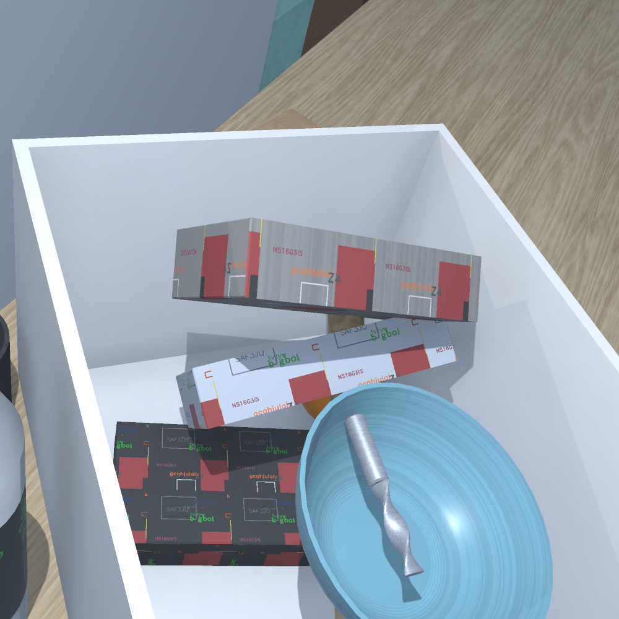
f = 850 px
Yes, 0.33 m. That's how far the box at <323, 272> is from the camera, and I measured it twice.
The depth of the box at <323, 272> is 0.33 m.
